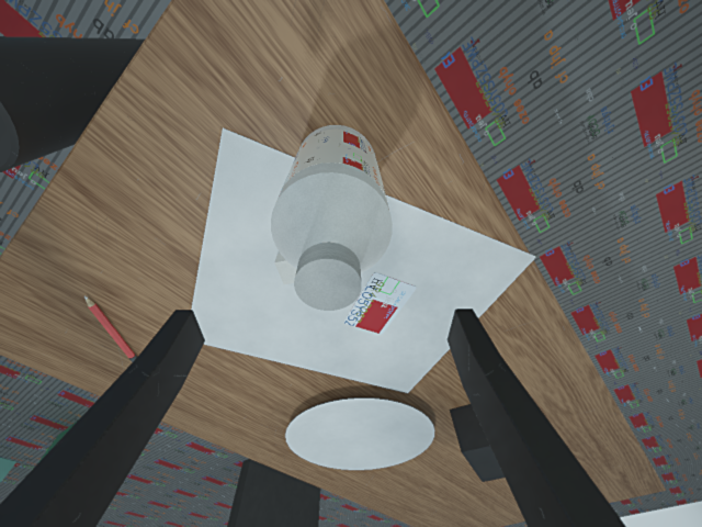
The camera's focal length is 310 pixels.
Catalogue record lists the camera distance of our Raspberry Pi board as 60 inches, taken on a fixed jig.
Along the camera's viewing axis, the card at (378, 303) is 14 inches out.
